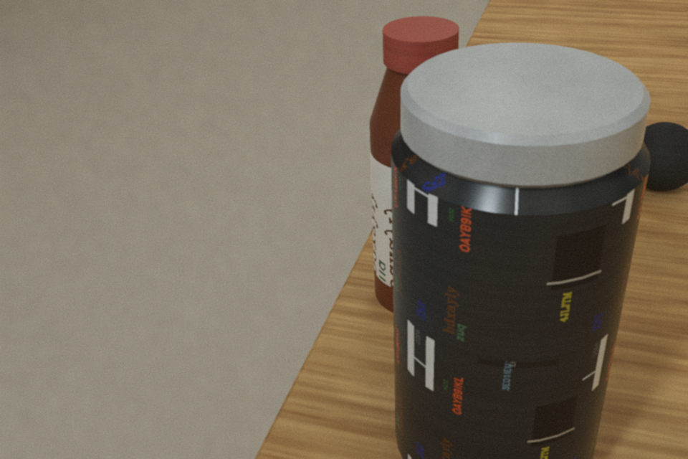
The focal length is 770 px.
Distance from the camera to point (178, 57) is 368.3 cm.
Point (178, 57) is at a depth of 368.3 cm.
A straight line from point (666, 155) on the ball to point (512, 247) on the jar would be 32.9 cm long.
